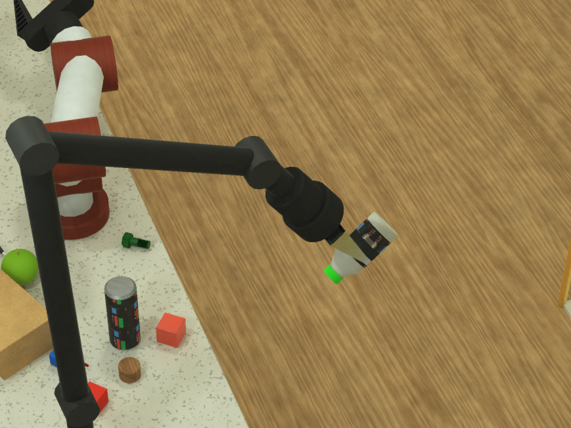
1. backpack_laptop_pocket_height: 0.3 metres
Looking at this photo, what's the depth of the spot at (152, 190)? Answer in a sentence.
It's roughly 3.93 metres from the lens.
